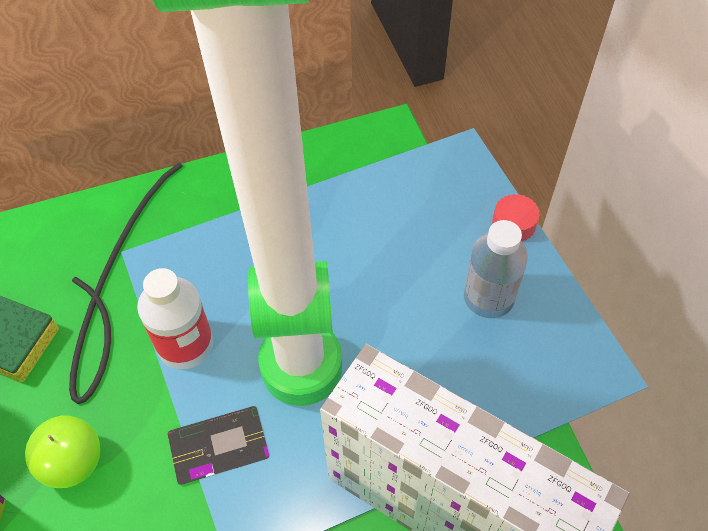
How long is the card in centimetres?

8.6

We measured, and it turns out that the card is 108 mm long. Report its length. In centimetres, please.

10.8

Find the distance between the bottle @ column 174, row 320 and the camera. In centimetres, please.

93.9

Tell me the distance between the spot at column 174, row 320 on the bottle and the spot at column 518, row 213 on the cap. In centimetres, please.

47.4

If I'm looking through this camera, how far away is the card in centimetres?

97.8

